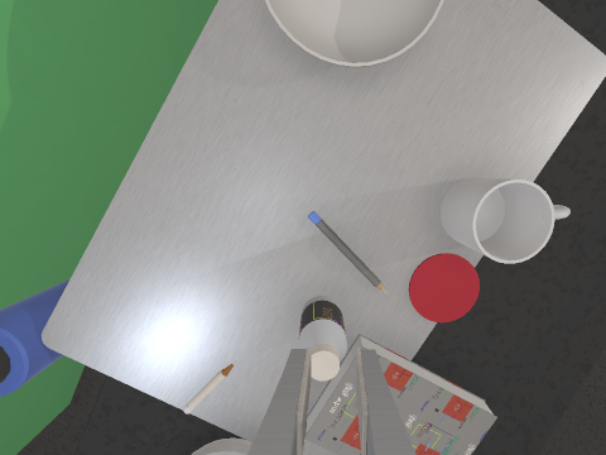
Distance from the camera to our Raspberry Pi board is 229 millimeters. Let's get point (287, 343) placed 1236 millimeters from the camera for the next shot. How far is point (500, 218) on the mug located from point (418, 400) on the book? roughly 240 millimeters
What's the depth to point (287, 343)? 418 millimeters from the camera.
